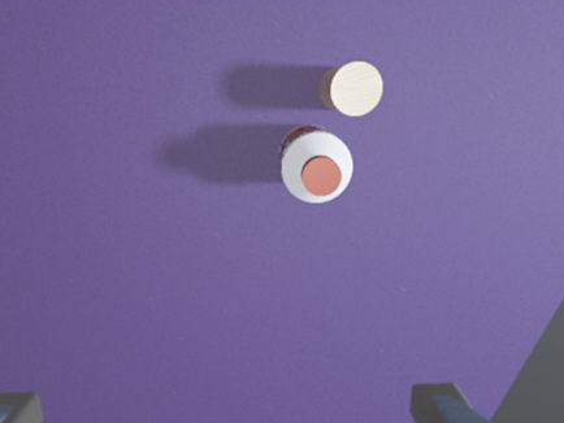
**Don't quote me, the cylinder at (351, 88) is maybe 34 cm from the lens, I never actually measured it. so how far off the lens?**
I'd estimate 34.4 cm.

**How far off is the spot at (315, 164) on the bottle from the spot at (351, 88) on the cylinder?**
Just about 7 cm.

